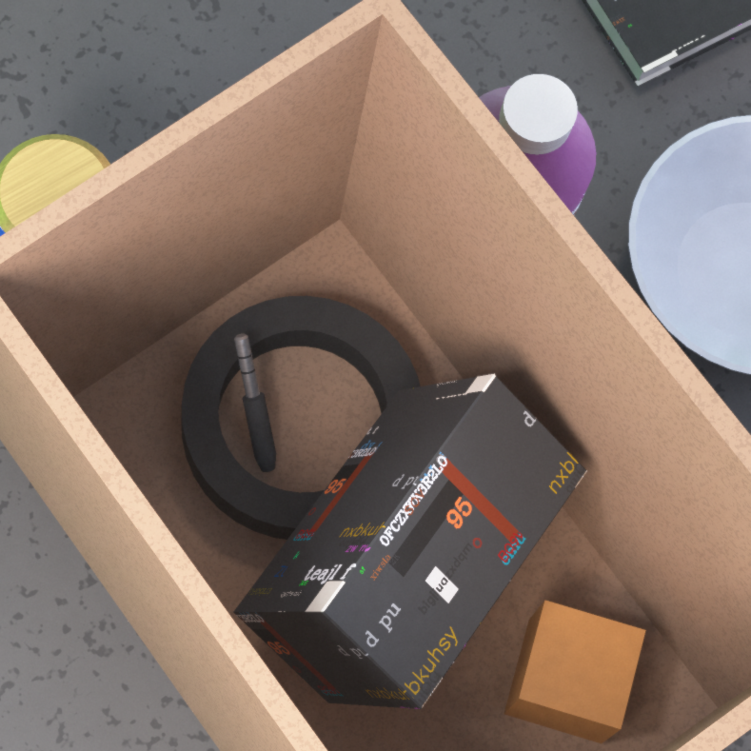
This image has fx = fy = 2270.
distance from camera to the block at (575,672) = 0.964 m.
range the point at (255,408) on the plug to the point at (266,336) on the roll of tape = 0.035 m.
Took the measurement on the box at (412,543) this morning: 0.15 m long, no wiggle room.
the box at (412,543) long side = 0.15 m.
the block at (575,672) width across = 0.05 m.
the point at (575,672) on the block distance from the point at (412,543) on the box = 0.119 m.
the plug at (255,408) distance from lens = 1.041 m.
